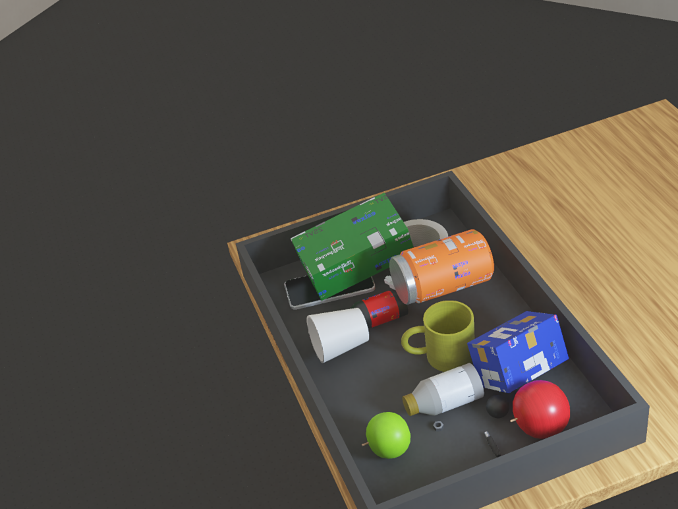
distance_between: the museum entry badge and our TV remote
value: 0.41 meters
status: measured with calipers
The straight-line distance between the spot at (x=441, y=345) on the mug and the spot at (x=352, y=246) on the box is 0.23 meters.
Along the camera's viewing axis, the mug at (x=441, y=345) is 1.57 meters out.
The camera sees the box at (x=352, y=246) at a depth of 1.69 meters.
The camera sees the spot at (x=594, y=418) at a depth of 1.5 meters.
